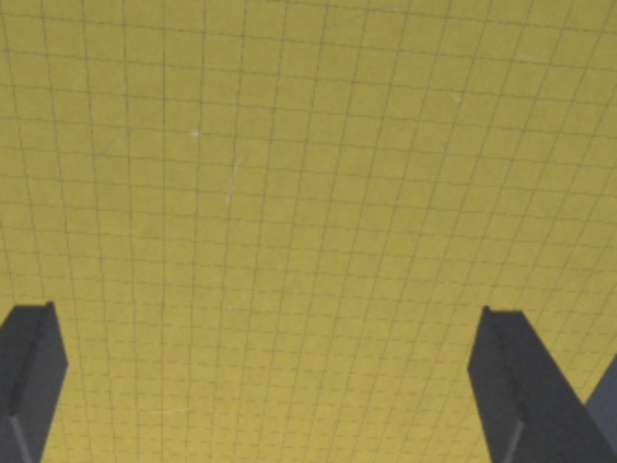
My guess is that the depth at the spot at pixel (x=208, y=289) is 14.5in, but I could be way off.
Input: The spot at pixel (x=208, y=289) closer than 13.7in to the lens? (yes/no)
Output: Yes.
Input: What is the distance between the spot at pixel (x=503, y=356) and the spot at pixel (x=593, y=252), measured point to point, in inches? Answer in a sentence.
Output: I'd say 6.9in.
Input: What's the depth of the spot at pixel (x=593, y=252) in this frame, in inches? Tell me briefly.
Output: Close to 11.3in.
